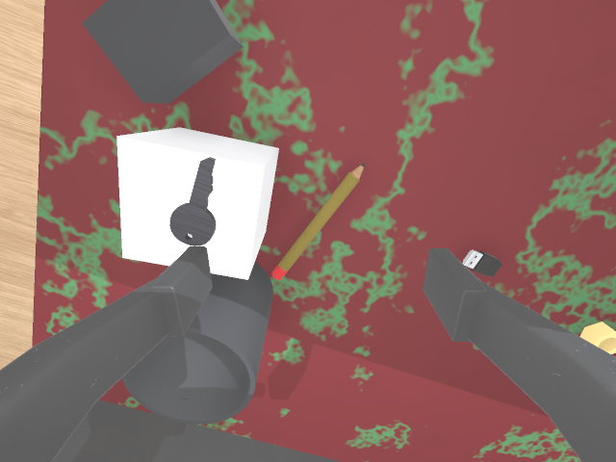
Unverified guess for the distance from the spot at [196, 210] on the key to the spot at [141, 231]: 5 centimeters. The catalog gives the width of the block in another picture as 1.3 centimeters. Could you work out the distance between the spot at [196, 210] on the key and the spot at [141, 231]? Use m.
0.036 m.

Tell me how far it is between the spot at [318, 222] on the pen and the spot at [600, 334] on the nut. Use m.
0.271 m.

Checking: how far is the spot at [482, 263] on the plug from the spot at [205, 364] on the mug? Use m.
0.233 m.

